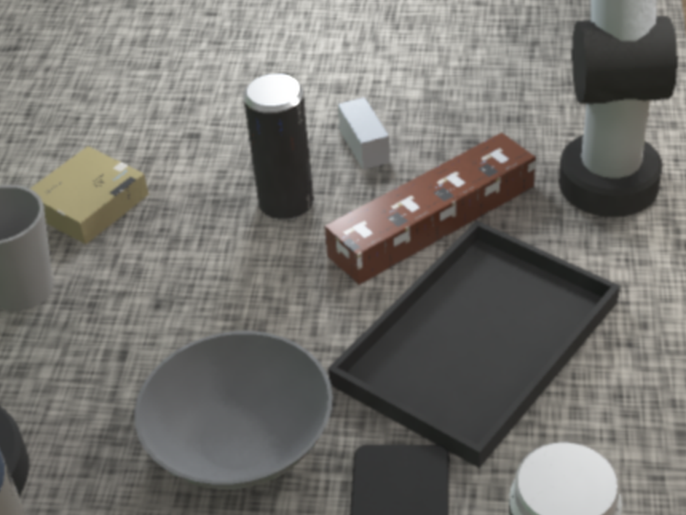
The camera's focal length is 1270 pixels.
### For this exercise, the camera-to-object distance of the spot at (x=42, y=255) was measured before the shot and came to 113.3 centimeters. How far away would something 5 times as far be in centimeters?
566.5 centimeters

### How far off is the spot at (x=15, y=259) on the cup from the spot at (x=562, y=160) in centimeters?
51.5 centimeters

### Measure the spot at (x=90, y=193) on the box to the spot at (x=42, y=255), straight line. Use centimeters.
11.5 centimeters

